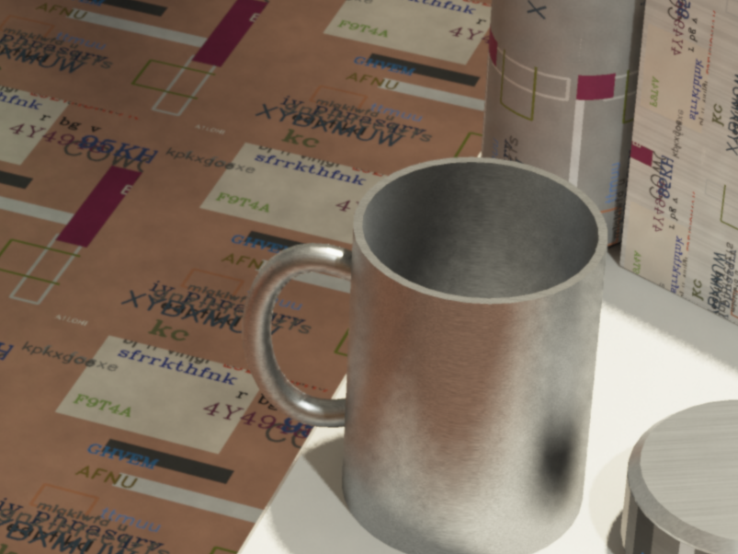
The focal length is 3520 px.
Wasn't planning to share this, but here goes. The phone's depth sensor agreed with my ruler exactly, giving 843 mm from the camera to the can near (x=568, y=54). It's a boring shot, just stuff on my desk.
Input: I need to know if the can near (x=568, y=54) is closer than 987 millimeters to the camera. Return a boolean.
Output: true
